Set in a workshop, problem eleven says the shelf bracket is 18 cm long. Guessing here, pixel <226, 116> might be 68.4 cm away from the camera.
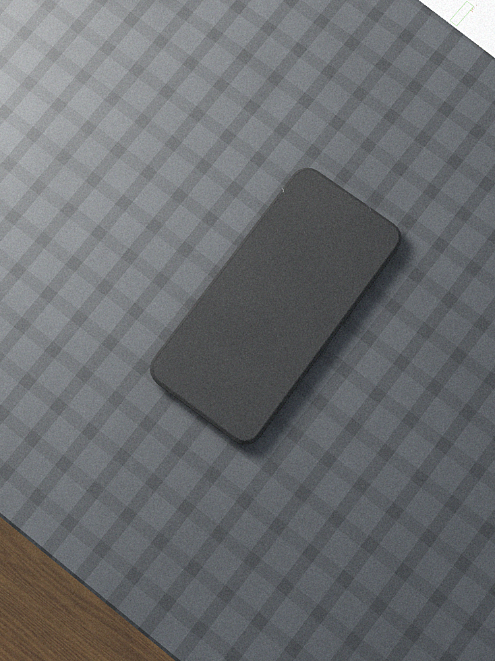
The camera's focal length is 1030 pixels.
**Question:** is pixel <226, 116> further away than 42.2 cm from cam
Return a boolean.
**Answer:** True

